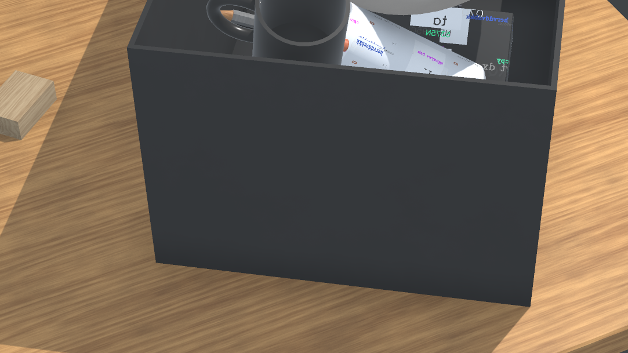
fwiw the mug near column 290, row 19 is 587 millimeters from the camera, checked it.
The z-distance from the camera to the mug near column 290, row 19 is 587 millimeters.
